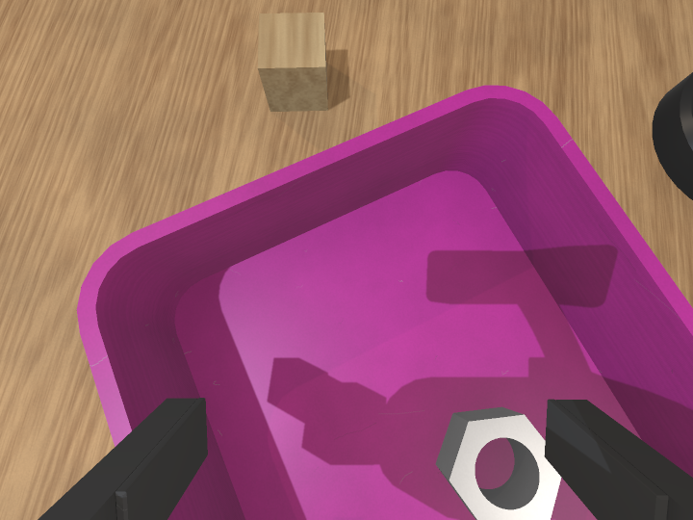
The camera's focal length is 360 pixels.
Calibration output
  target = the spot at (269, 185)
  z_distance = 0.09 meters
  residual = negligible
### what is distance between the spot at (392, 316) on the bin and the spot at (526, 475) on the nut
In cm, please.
5.9 cm

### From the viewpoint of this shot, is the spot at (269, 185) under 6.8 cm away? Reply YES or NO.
NO

